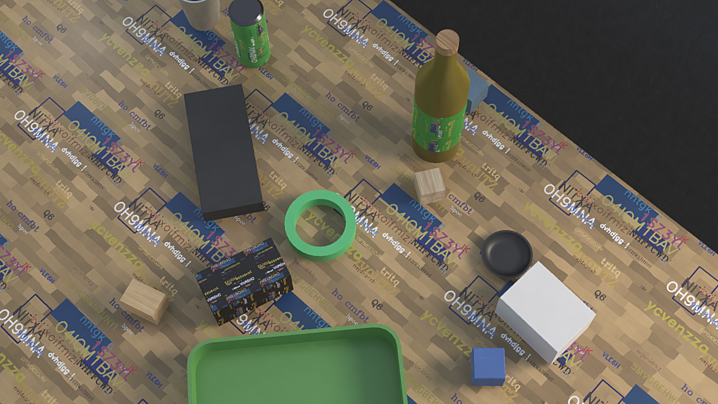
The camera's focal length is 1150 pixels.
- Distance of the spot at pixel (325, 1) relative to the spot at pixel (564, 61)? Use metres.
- ~0.59m
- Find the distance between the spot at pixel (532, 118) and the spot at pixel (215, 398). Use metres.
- ~0.64m
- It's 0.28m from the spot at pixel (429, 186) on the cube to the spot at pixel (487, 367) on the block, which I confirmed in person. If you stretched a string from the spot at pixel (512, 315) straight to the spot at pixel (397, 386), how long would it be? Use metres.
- ~0.19m
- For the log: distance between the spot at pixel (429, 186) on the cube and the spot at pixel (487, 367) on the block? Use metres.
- 0.28m
